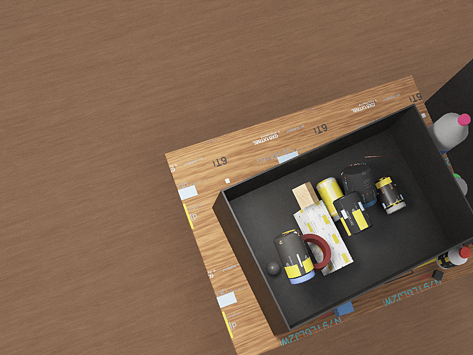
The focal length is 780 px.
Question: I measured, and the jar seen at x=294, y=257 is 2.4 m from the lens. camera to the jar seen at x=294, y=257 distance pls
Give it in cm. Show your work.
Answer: Depth ~ 240.0 cm (as stated)
So the depth is 240.0 cm.
